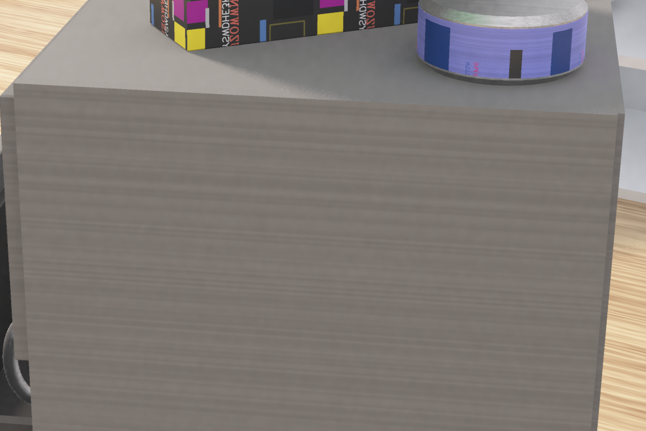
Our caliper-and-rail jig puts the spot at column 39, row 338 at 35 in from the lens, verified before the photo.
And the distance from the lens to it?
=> Depth: 35 in.
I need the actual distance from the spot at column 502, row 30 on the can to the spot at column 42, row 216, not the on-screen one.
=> I get 9.7 in.
